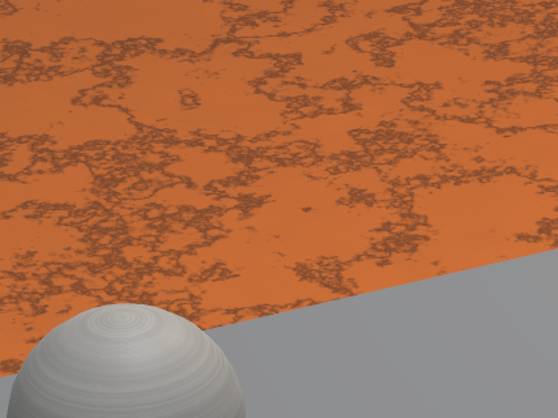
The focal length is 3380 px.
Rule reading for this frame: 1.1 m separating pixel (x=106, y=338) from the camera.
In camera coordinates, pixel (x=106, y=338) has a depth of 1.1 m.
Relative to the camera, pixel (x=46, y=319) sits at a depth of 3.52 m.
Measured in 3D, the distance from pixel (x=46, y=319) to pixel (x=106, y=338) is 2.43 m.
